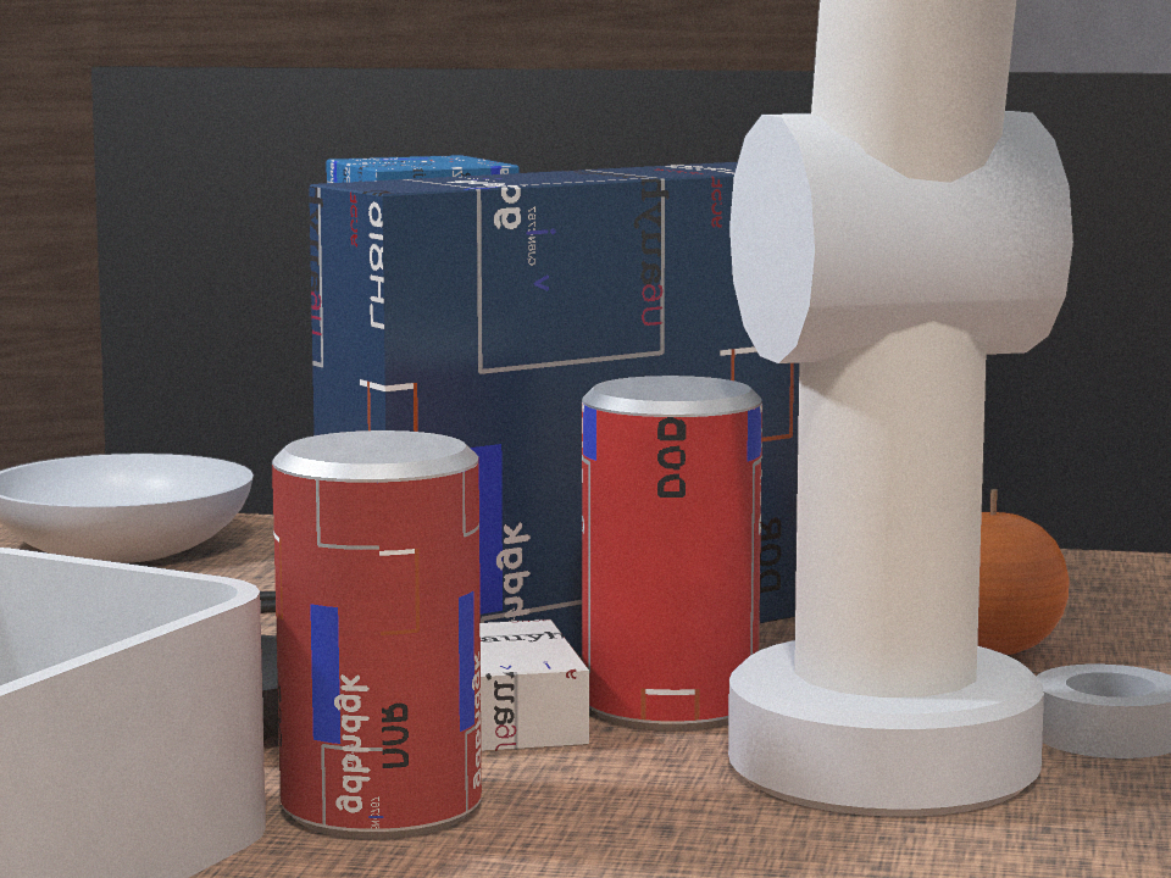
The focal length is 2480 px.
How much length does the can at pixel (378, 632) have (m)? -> 0.132
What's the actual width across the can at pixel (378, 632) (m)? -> 0.065
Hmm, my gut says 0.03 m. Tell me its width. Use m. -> 0.065
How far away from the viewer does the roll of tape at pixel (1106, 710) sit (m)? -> 0.869
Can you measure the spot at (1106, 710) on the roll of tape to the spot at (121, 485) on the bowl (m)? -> 0.561
